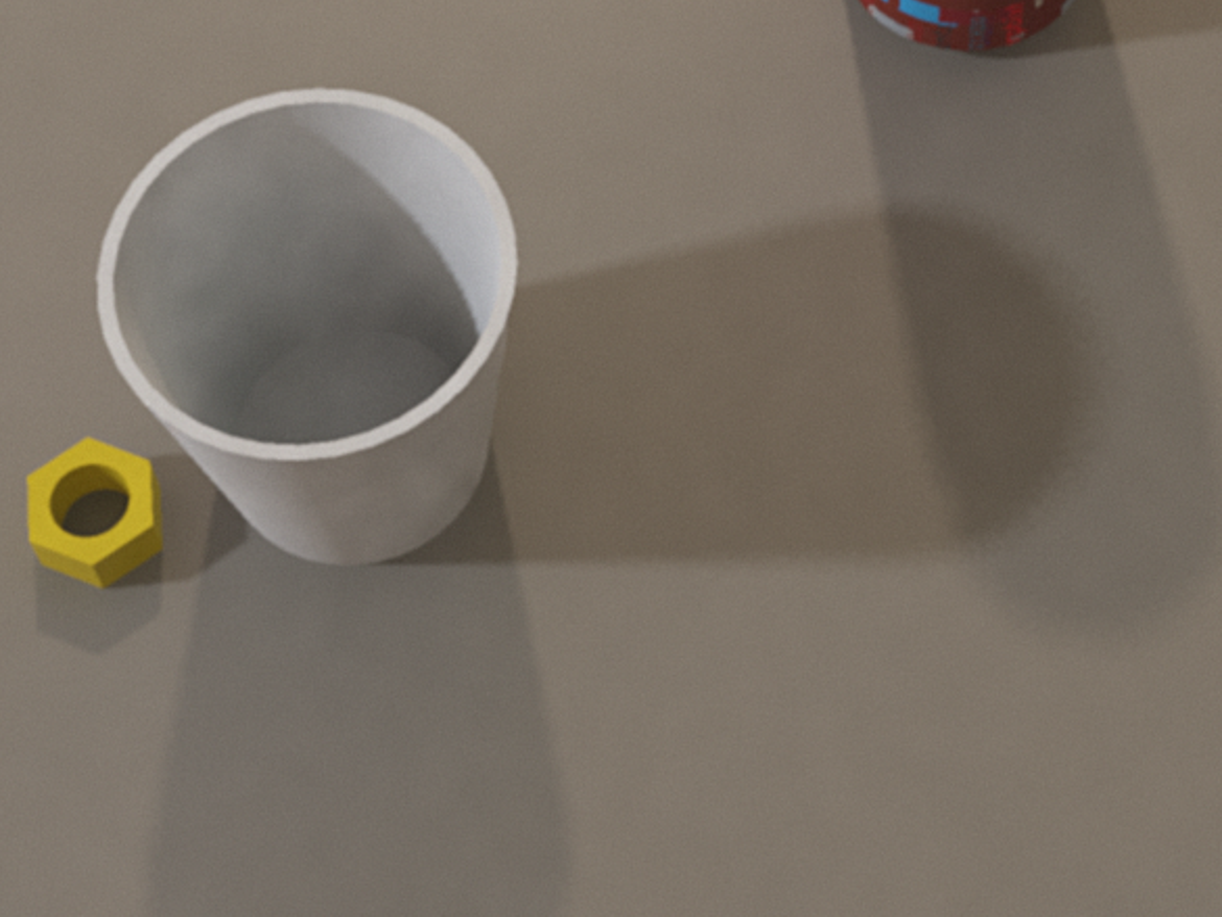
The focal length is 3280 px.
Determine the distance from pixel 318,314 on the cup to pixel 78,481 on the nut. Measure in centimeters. 6.2 centimetres
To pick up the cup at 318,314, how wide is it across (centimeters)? 8 centimetres
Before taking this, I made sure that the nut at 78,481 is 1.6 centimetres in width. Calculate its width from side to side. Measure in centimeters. 1.6 centimetres
